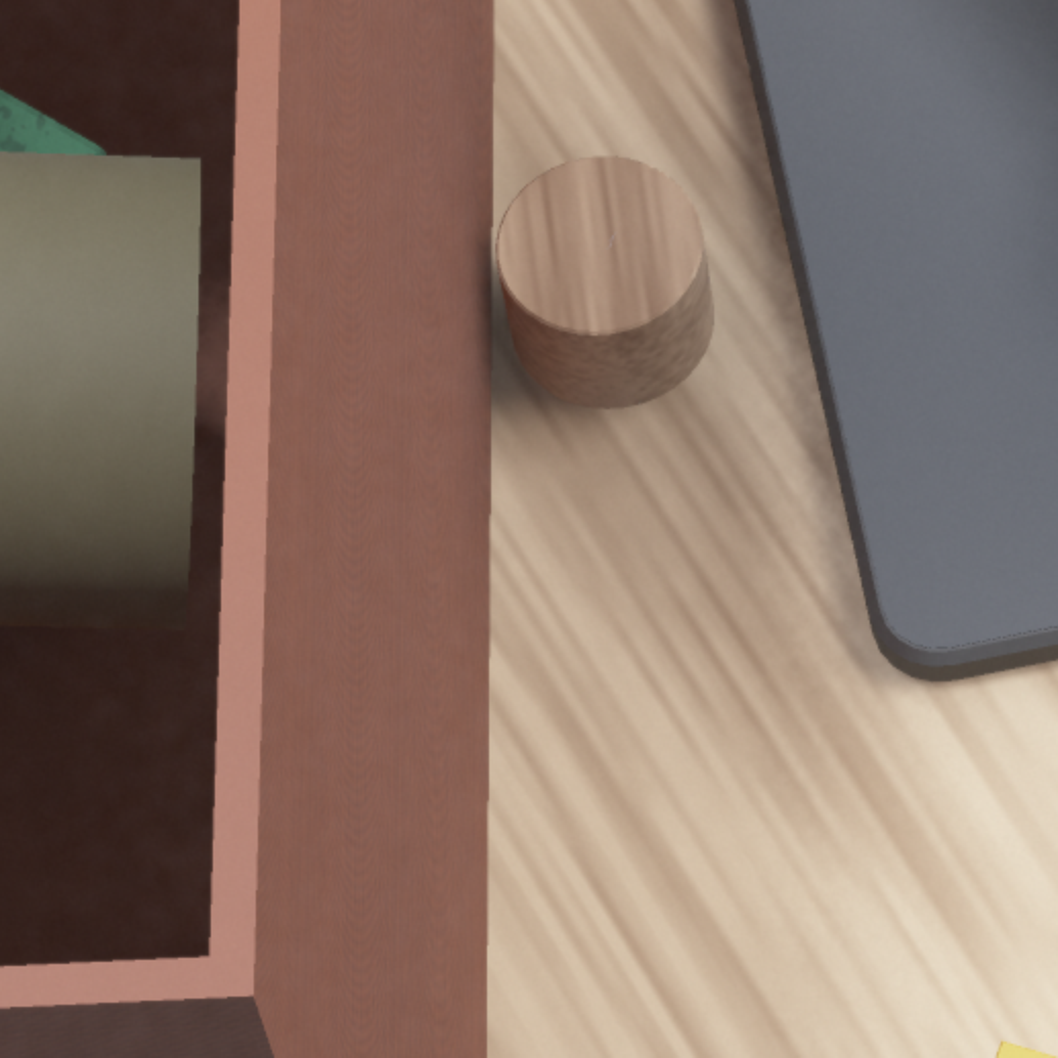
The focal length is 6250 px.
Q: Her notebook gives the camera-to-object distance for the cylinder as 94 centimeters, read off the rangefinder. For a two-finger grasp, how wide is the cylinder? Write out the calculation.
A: Depth = 94.0 cm (given)
Endpoints: (506, 302), (707, 262)
Span in pixels = sqrt((707 - 506)^2 + (302 - 262)^2) = 205 px
Physical span = depth * span in pixels / focal length = 94.0 * 205 / 6250 = 3.1 cm
